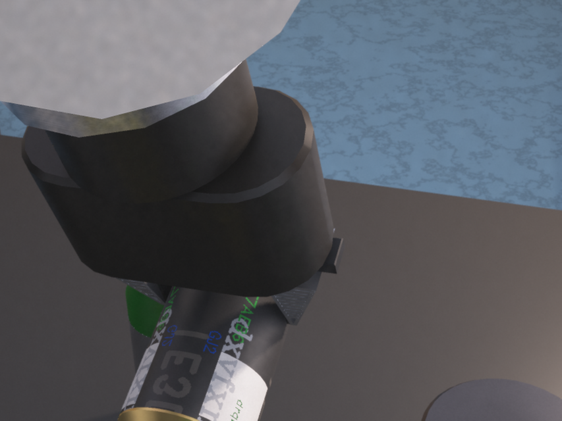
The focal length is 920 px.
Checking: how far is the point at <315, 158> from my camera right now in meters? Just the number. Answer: 0.303
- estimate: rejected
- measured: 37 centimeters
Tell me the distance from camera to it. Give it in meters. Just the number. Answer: 0.37
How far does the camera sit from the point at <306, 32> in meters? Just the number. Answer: 3.786
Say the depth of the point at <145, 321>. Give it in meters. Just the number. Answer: 0.602
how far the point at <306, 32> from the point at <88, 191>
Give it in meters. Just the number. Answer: 3.511
